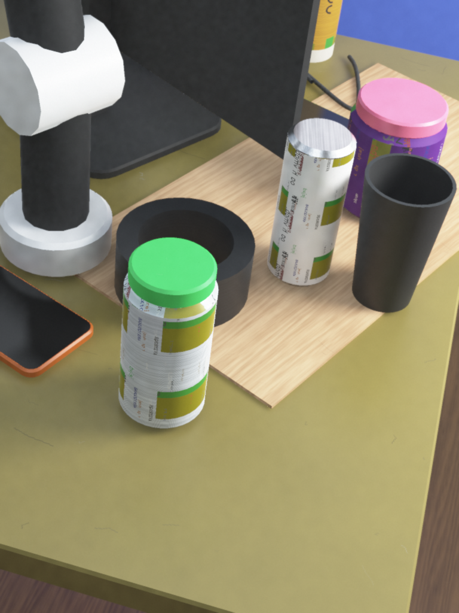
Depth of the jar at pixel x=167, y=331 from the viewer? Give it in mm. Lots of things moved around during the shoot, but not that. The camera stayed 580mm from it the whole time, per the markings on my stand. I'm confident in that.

580mm

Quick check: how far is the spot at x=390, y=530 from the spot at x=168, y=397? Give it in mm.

147mm

